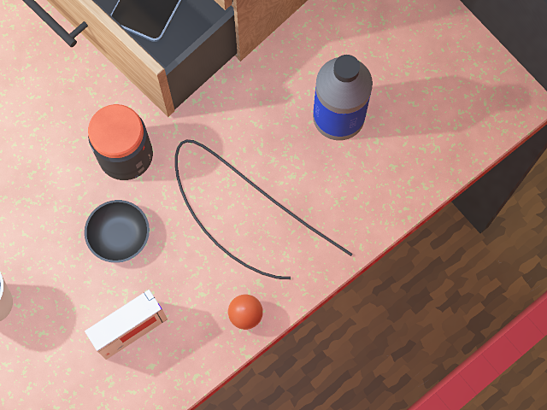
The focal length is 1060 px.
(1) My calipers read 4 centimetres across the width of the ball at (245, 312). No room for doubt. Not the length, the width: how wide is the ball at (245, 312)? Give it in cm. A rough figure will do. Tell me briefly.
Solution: For the ball at (245, 312), the width is 4 centimetres.
